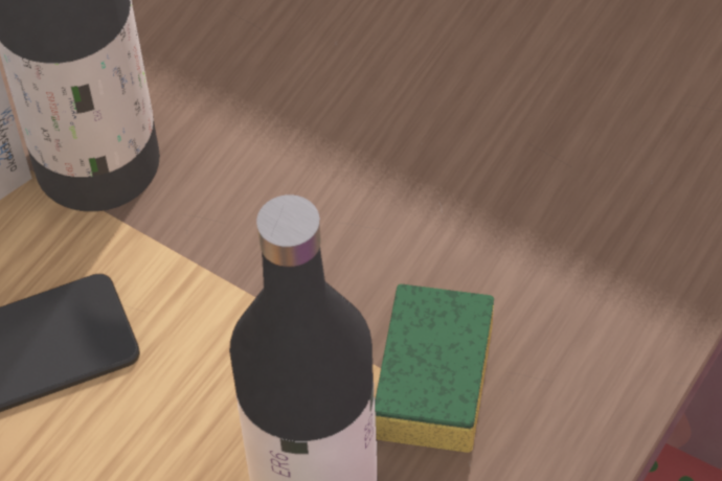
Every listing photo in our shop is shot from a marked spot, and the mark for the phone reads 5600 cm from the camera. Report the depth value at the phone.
It looks closer to 121.1 cm, so I'd double-check that 5600 cm.
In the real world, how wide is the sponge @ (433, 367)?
Approx. 6.2 cm
